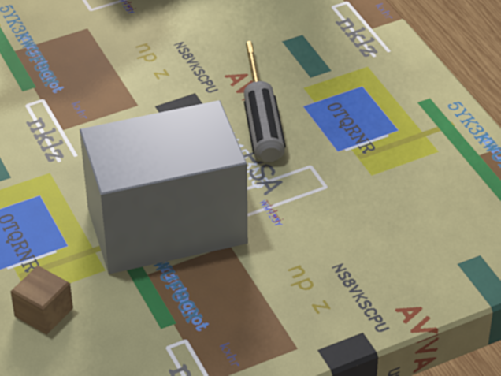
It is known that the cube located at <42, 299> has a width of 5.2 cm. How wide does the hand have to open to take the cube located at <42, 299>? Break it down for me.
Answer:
True size = 5.2 cm, as given
So the width is 5.2 cm.
